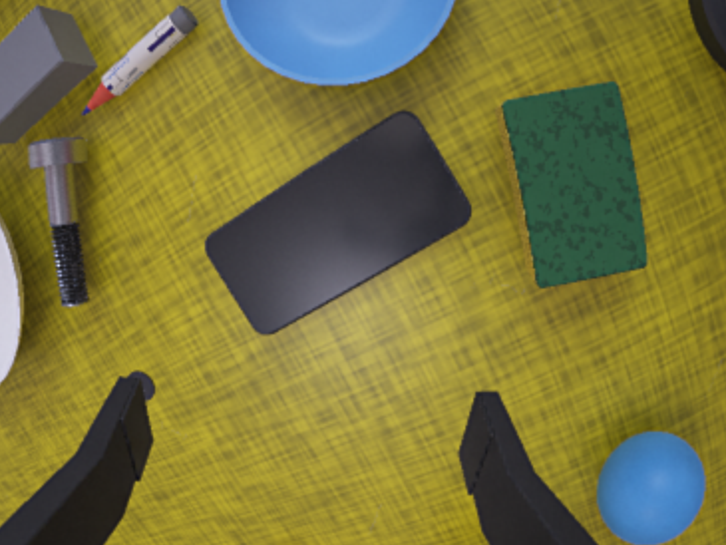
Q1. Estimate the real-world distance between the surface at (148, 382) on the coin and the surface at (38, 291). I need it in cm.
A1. Roughly 10.7 centimeters

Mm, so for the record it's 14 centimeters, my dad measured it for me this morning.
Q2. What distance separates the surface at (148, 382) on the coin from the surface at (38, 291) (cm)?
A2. 14 centimeters

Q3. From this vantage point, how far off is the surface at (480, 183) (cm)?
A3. Roughly 35.8 centimeters

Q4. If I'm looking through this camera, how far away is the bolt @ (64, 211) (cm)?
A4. Roughly 37.2 centimeters

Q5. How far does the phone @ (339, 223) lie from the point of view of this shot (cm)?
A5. Roughly 36.7 centimeters

